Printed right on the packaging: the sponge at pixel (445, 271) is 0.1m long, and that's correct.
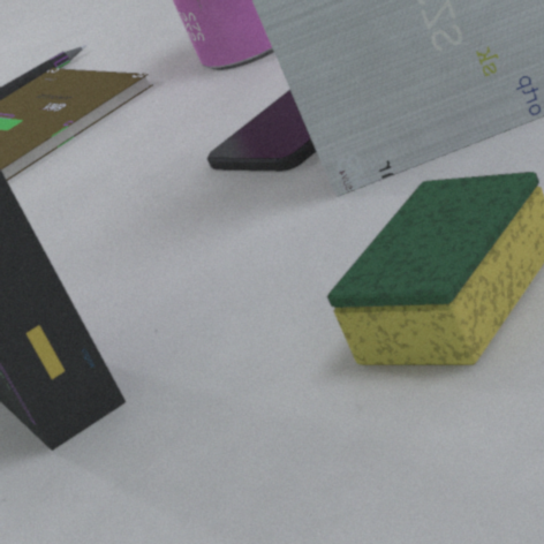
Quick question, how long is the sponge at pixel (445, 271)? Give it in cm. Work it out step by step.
True size = 10.0 cm (your figure)
Answer: 10.0 cm
